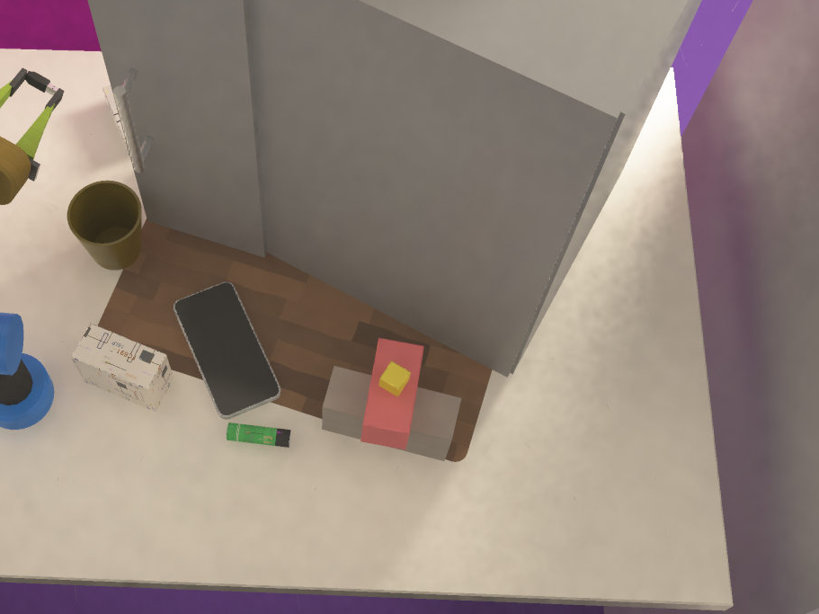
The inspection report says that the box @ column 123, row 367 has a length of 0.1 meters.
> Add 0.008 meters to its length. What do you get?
0.108 meters
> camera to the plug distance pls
1.193 meters
